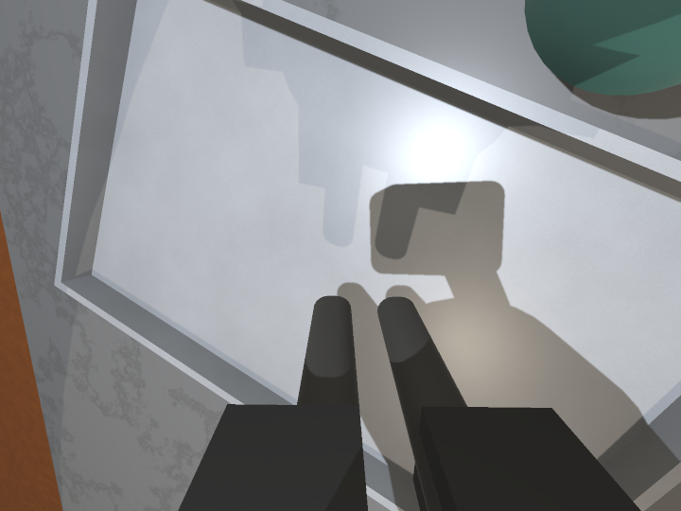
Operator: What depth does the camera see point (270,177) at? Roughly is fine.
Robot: About 0.14 m.
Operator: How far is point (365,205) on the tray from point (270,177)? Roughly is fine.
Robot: About 0.05 m.
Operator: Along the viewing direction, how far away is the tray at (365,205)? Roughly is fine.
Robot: About 0.13 m.
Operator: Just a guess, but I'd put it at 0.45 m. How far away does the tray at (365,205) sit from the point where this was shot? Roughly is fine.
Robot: About 0.13 m.
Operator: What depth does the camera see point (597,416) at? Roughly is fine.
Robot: About 0.13 m.
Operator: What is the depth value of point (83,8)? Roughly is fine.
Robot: About 0.16 m.
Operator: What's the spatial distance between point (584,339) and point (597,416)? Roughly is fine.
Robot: About 0.04 m.
